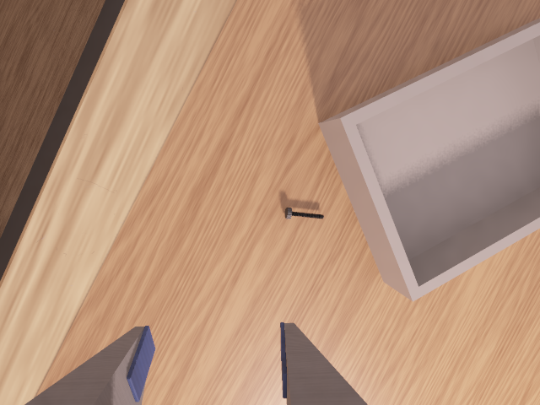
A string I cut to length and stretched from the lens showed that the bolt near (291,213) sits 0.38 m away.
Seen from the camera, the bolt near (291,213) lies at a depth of 0.38 m.
